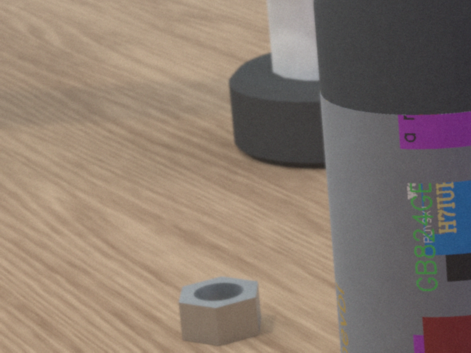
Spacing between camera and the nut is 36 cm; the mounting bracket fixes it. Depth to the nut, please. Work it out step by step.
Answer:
Depth ≈ 36.0 cm, as given
So the depth is 36.0 cm.
